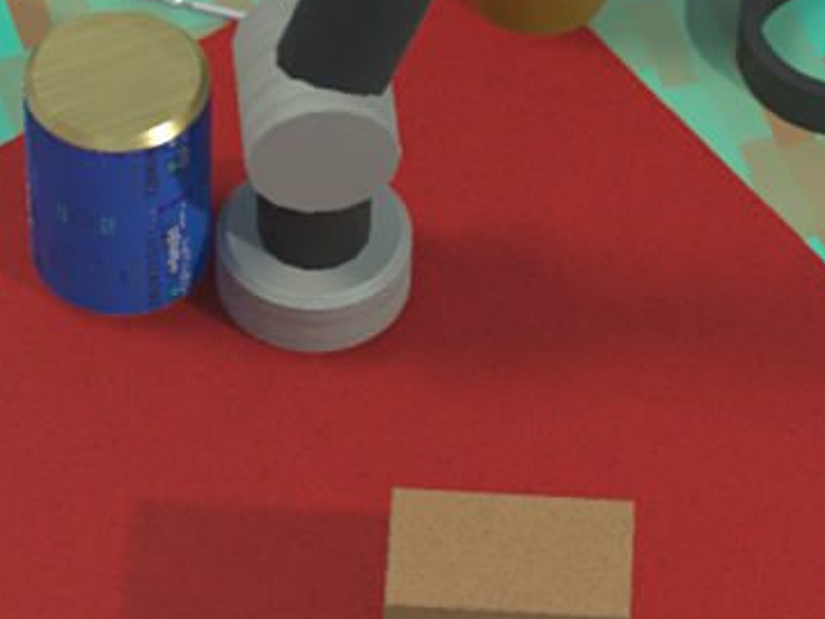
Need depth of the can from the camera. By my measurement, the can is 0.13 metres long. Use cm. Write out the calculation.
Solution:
Real span = 13.0 cm (as stated)
Edges: (114, 10), (123, 314)
Span in pixels = √((123 − 114)² + (314 − 10)²) = 304 px
Focal length ≈ 5370 px
Depth = focal length × real span ÷ span in pixels = 5370 × 13.0 ÷ 304 = 229.6 cm
